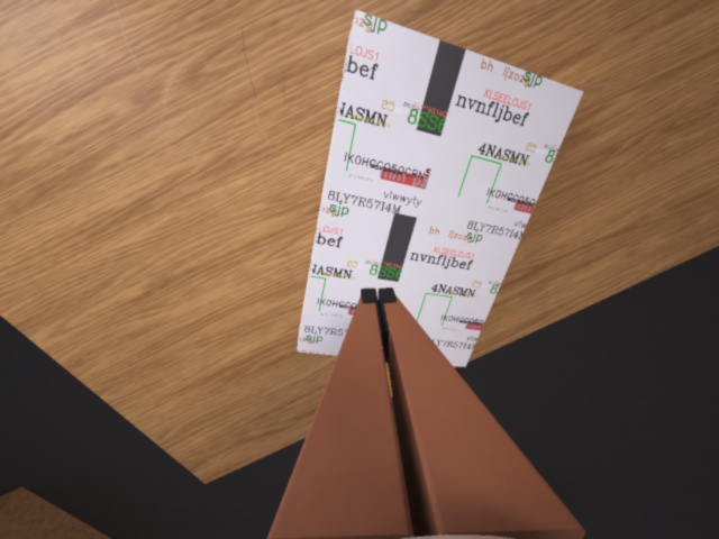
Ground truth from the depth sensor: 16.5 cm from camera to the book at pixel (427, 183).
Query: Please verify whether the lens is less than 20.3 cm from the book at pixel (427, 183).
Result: Yes.
